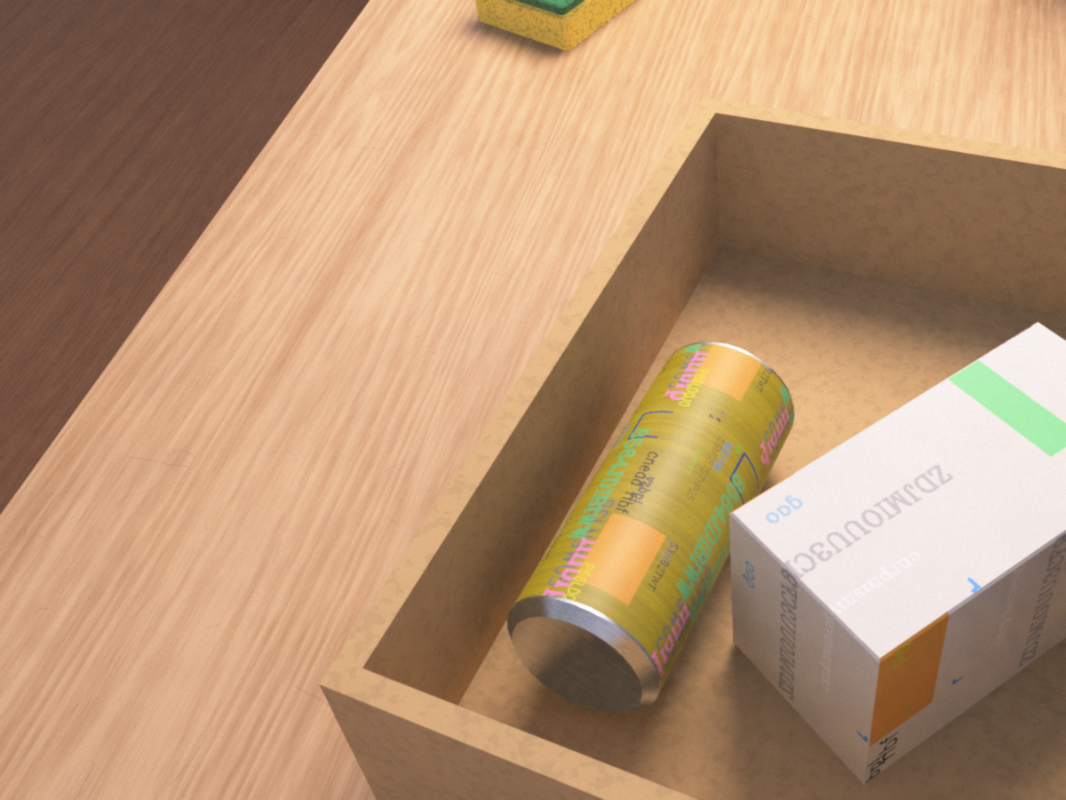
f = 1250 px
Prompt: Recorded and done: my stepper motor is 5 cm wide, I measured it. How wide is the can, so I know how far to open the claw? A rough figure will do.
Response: 5 cm

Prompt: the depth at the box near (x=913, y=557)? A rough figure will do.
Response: 35 cm

